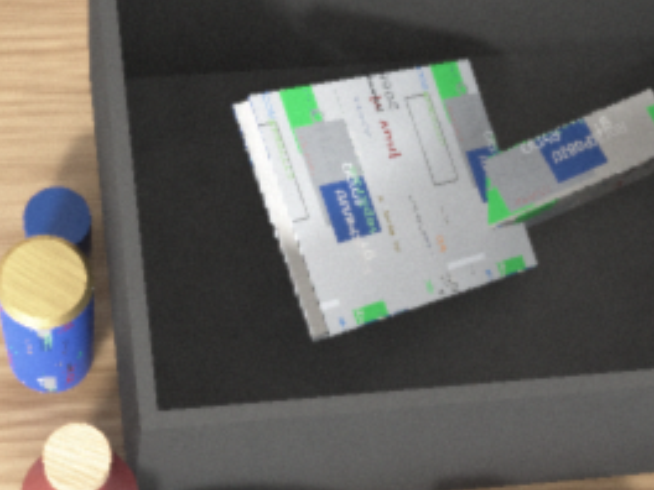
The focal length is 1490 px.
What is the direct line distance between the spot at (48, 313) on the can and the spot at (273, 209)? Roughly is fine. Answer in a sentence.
Going straight from the spot at (48, 313) on the can to the spot at (273, 209) covers 14 cm.
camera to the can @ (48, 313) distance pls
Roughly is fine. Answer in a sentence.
The can @ (48, 313) sits 78 cm from the camera.
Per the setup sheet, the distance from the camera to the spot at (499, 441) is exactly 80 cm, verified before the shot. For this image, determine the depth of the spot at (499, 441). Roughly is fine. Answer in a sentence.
The spot at (499, 441) is at a depth of 80 cm.
